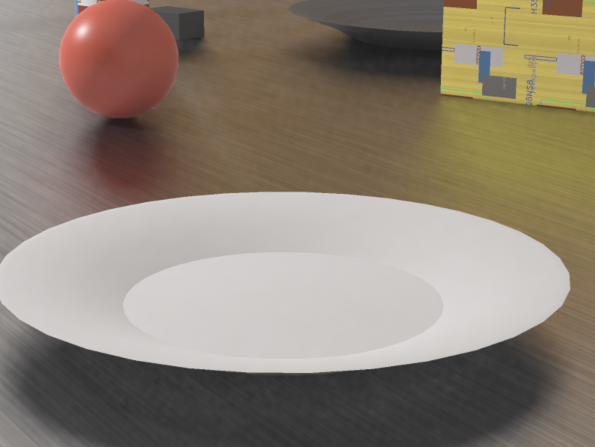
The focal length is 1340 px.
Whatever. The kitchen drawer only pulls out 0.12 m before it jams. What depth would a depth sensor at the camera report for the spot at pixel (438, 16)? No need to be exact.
~1.16 m
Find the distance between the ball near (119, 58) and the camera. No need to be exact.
~0.73 m
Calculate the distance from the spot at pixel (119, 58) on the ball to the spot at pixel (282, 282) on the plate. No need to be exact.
~0.29 m
